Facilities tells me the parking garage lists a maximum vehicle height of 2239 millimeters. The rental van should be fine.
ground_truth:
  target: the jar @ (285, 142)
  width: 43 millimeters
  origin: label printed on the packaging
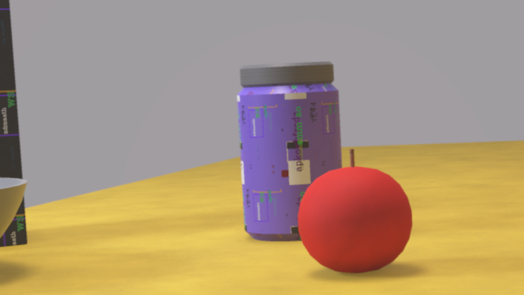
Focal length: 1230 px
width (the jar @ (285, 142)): 43 millimeters
